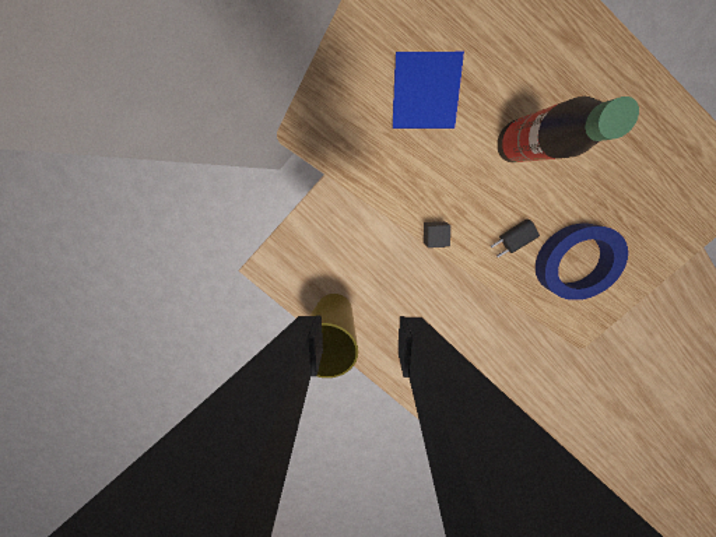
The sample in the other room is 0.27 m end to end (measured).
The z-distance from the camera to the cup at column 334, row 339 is 0.4 m.
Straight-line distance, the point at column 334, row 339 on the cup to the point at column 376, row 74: 0.37 m.
